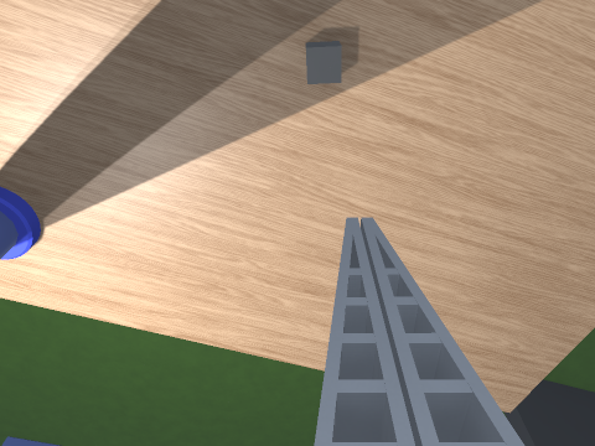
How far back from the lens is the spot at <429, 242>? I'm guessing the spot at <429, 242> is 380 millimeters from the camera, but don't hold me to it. about 487 millimeters
